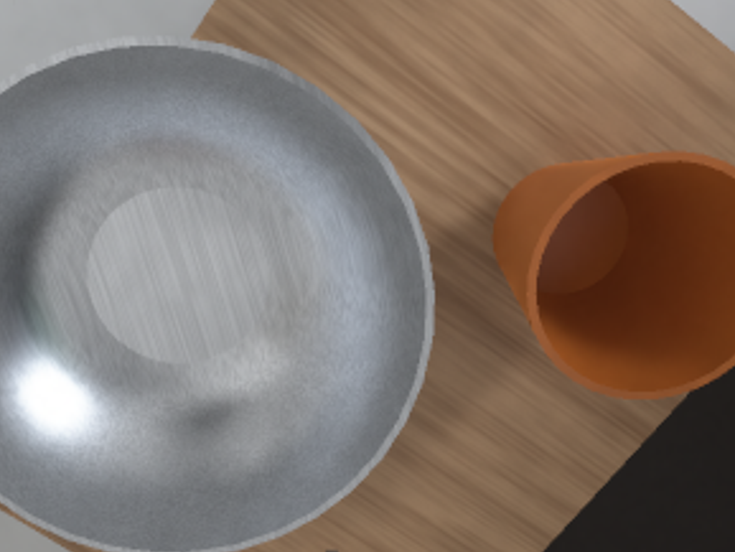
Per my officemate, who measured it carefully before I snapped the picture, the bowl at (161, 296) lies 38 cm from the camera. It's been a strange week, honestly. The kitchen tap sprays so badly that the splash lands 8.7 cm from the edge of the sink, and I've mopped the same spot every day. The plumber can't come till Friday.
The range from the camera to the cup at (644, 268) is 39 cm.
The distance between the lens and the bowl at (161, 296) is 38 cm.
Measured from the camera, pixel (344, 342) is 37.5 cm away.
